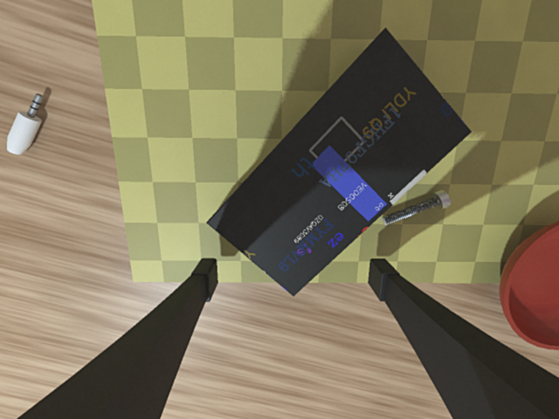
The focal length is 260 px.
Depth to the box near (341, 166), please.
Approx. 13.3 cm

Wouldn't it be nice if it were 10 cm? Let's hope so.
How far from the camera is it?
Approx. 13.3 cm

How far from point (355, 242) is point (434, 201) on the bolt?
Approx. 5.3 cm

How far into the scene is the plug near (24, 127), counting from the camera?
Approx. 14.3 cm

